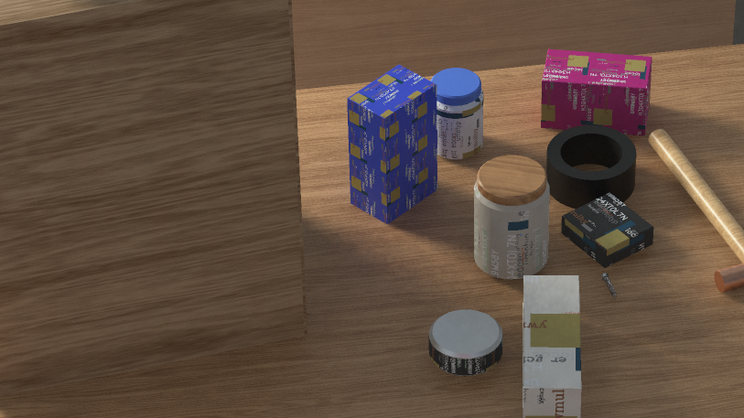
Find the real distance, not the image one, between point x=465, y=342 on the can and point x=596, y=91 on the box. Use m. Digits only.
0.47
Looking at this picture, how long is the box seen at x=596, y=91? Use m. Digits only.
0.13
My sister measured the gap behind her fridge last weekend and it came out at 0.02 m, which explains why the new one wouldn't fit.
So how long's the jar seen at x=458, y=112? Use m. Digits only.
0.11
